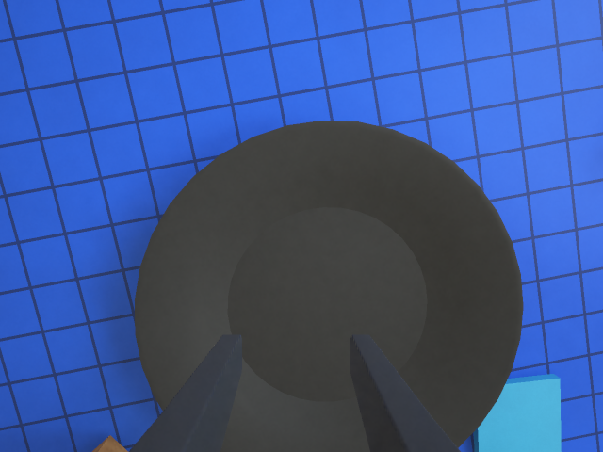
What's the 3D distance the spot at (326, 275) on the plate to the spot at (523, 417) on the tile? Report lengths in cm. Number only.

14.5

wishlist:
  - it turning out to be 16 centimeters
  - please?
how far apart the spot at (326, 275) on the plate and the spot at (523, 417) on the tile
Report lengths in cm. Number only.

14.5

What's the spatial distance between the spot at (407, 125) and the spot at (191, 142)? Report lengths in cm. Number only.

11.7

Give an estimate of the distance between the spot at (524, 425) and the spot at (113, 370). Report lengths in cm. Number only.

24

